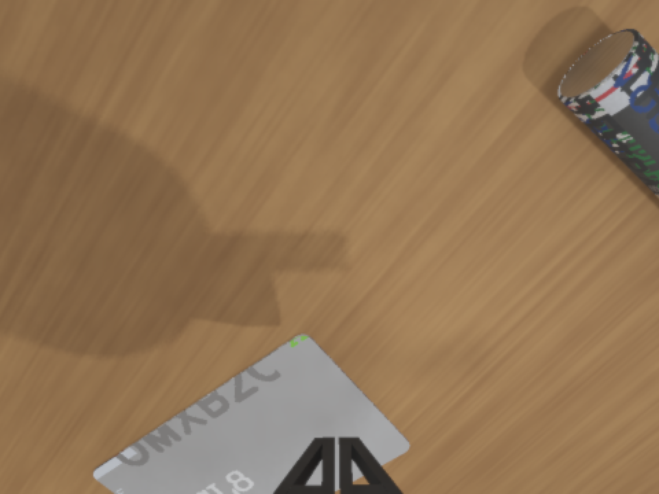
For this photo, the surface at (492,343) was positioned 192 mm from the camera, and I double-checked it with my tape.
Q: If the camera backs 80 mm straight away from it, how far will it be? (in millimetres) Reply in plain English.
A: That comes to 272 mm.
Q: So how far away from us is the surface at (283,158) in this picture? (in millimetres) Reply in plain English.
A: In camera coordinates, the surface at (283,158) has a depth of 162 mm.
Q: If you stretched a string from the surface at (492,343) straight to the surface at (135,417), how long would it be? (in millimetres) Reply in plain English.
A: The segment joining the surface at (492,343) and the surface at (135,417) has a length of 139 mm.
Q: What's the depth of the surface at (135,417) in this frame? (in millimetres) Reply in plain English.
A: Along the camera's viewing axis, the surface at (135,417) is 204 mm out.
